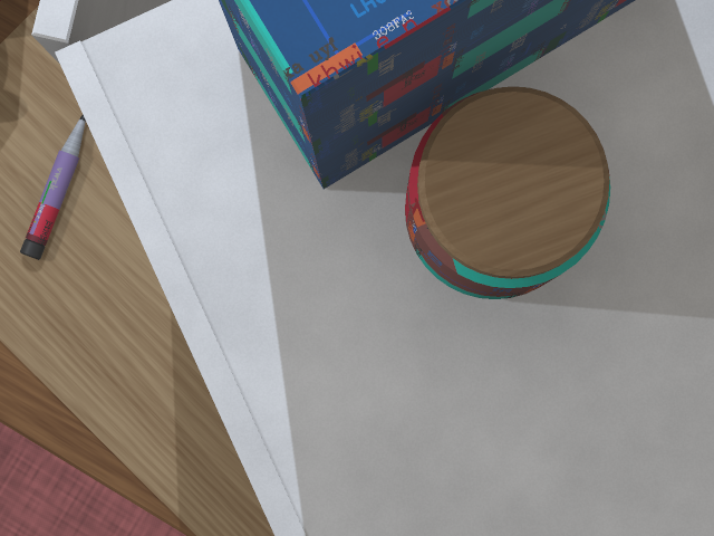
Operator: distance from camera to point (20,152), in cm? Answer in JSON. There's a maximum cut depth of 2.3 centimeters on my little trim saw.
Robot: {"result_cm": 113.8}
